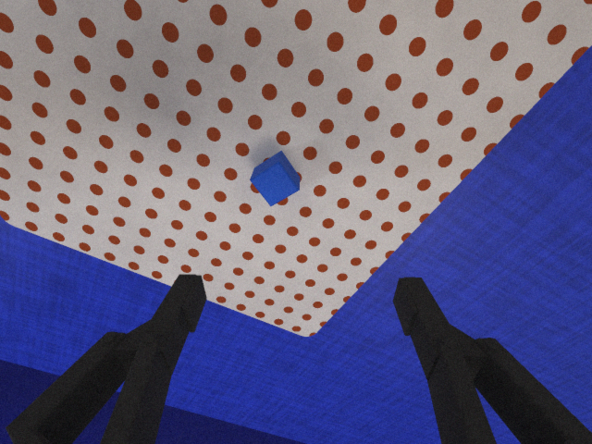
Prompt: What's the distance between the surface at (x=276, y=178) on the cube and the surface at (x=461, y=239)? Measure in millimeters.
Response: 169 millimetres

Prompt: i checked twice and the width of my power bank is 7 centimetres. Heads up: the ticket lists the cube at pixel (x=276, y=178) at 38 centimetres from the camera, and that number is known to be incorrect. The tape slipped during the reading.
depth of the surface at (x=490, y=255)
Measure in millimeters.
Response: 254 millimetres

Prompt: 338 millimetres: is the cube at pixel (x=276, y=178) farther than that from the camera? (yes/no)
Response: no

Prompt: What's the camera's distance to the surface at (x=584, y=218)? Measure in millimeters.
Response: 232 millimetres

